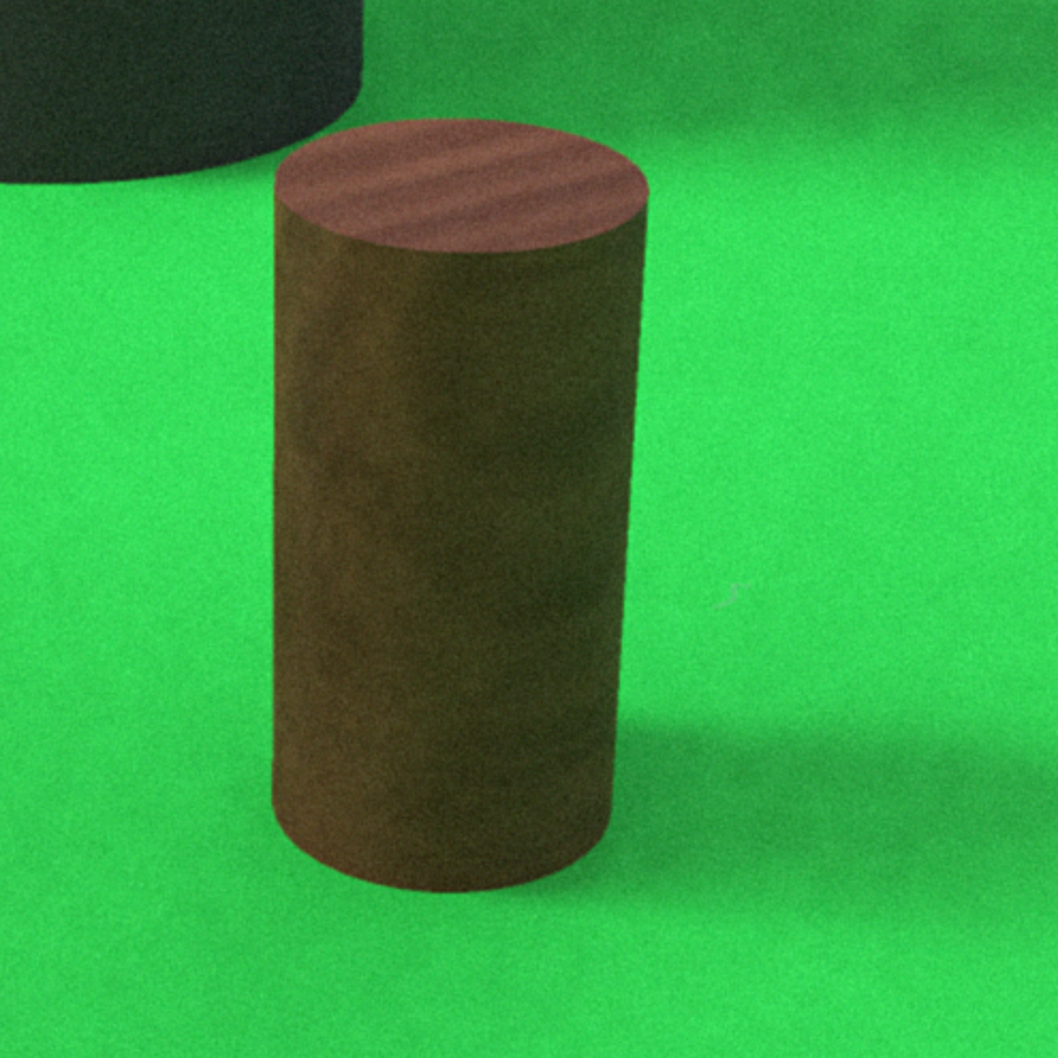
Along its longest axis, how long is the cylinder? It's about 66mm long.
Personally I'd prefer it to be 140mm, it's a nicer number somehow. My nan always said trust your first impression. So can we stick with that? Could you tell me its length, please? Roughly 66mm.
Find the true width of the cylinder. About 30mm.
